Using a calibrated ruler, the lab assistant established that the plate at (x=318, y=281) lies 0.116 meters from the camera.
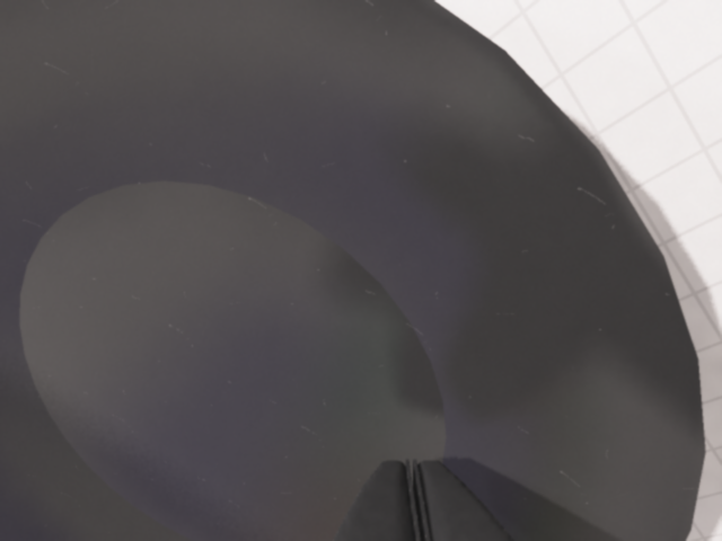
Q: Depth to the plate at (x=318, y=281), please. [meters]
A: 0.116 meters from the camera.
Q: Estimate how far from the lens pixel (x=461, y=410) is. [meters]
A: 0.119 meters.
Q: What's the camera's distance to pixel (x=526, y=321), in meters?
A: Depth: 0.097 meters.
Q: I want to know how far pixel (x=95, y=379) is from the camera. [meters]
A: That's 0.152 meters.
